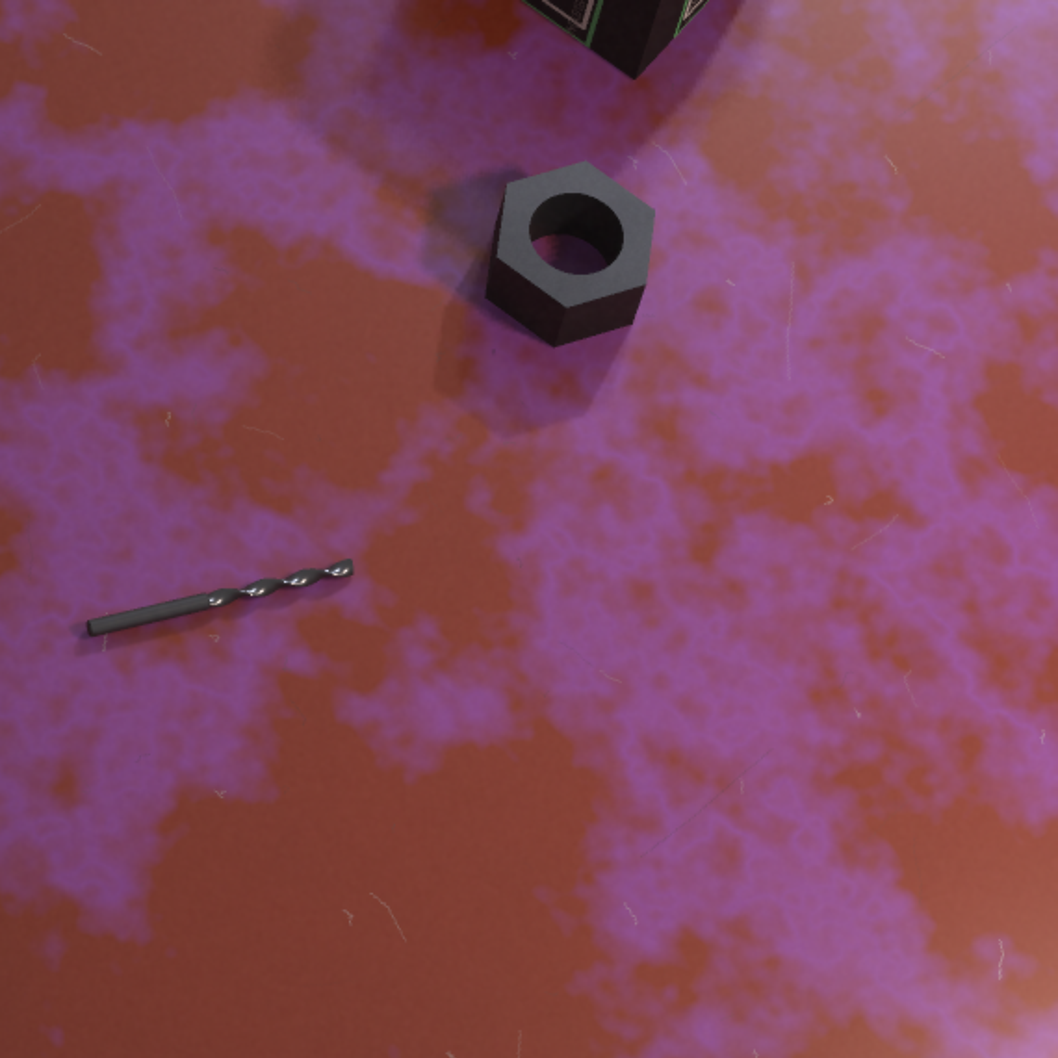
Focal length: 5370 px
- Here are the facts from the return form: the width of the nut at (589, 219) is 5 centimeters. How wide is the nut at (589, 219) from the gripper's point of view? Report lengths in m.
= 0.05
